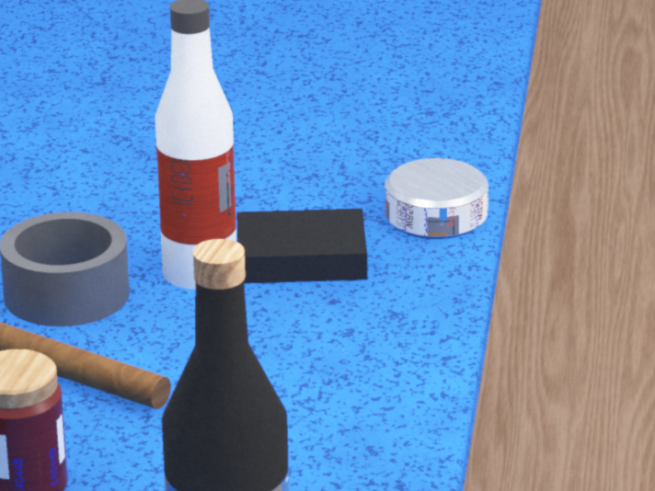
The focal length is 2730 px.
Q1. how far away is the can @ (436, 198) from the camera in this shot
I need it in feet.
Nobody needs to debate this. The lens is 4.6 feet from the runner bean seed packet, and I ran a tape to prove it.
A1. 7.3 feet

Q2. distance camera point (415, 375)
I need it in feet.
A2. 6.7 feet

